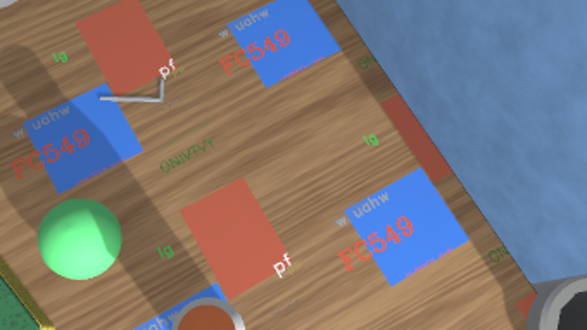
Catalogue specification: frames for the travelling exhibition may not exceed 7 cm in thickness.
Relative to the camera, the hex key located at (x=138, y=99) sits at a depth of 42 cm.
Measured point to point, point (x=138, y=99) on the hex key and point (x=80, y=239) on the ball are 14 cm apart.
